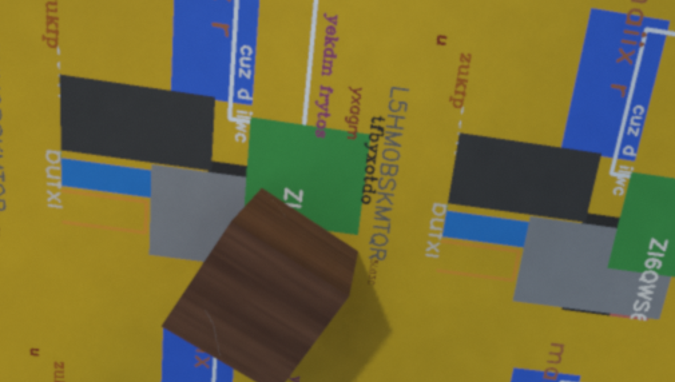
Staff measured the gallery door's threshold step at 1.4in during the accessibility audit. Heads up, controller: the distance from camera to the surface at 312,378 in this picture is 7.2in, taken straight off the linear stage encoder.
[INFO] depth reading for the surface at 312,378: 7.2in
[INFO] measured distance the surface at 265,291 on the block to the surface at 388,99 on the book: 2.3in
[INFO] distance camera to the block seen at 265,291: 5.7in
